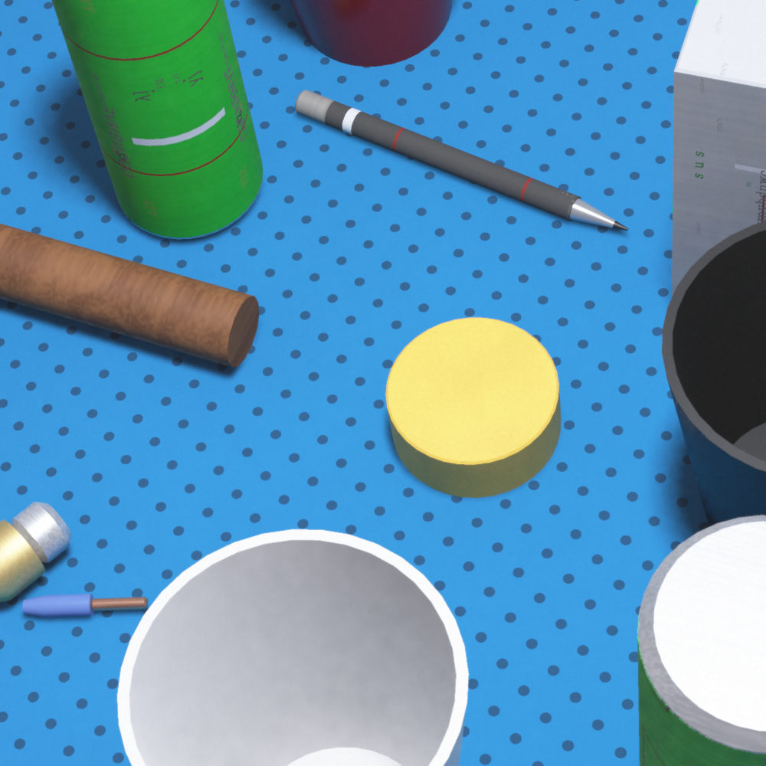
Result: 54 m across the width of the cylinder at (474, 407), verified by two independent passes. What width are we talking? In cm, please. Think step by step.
54 m can't be right, so I'll go by the picture.
Distance from the camera ≈ 72.8 cm
Endpoints: (389, 414), (559, 401)
Span in the image = sqrt((559 - 389)^2 + (414 - 401)^2) = 170 px
Focal length ≈ 2280 px
Real span = distance from the camera * span in the image / focal length = 72.8 * 170 / 2280 = 5.4 cm
